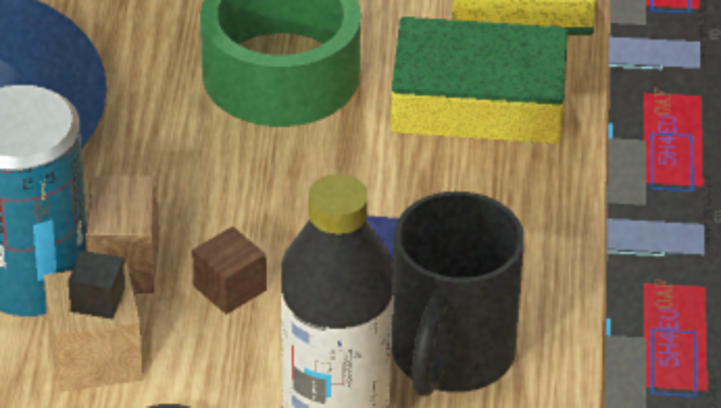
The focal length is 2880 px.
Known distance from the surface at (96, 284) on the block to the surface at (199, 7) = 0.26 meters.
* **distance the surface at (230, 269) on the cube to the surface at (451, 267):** 0.1 meters.
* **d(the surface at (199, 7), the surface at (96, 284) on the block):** 0.26 meters.
